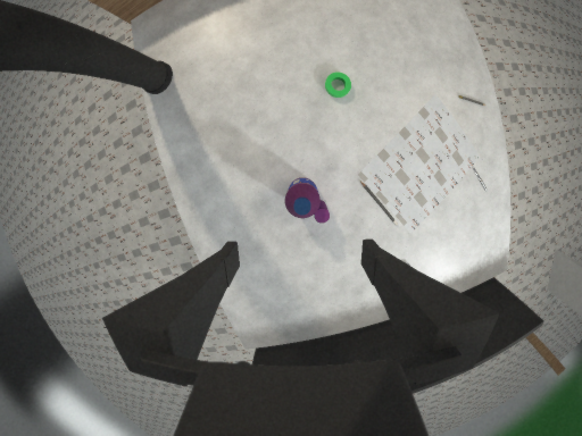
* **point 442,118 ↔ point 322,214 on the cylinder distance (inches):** 15.5
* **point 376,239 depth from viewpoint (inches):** 22.7
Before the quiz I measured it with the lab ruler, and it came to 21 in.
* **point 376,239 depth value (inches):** 21
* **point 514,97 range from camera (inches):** 37.3
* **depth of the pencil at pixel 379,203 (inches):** 19.8
